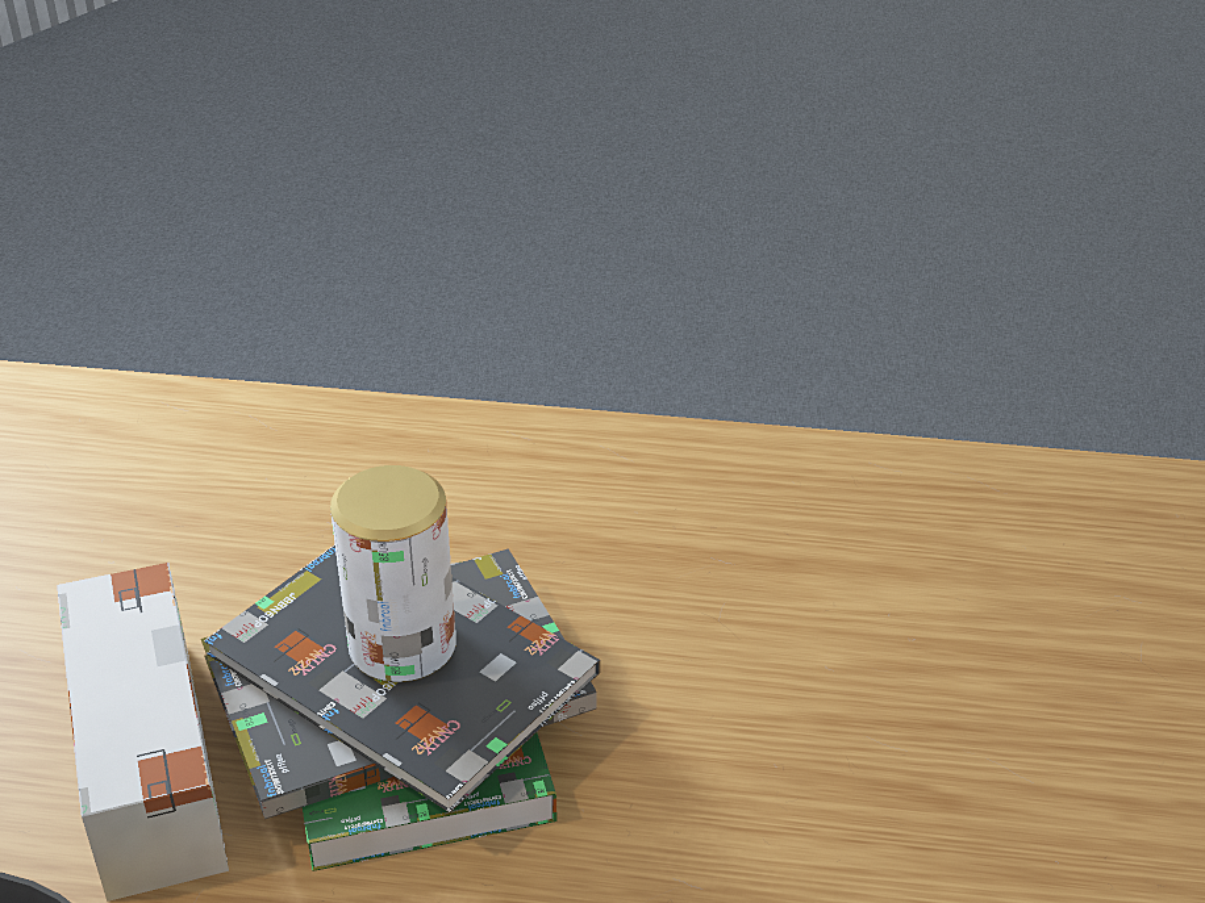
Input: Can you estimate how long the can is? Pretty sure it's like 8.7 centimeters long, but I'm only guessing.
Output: Looks like 13.2 centimeters.
